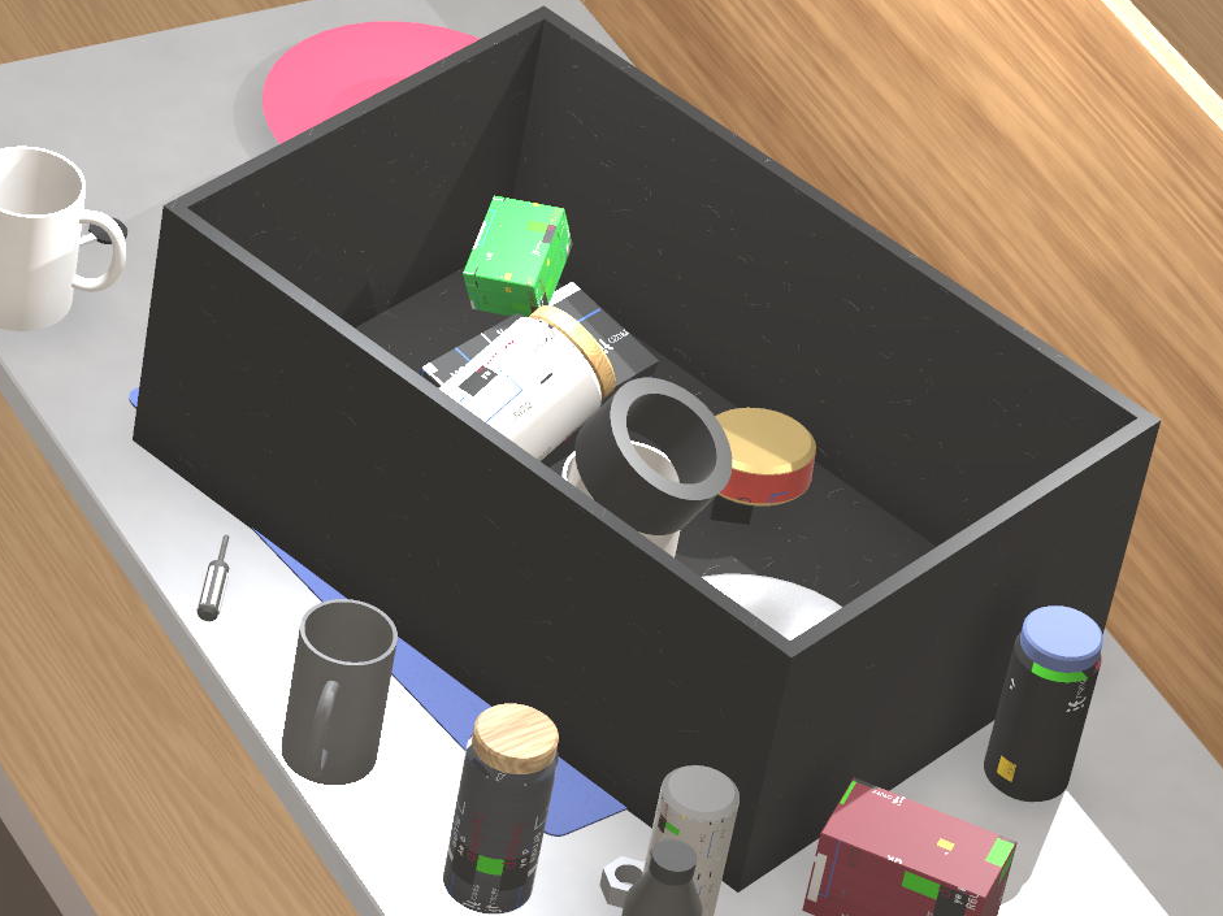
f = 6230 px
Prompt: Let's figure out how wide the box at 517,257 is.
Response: 0.07 metres

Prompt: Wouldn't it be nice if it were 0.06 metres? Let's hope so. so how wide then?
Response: 0.07 metres

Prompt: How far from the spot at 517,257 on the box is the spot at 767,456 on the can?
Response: 0.24 metres

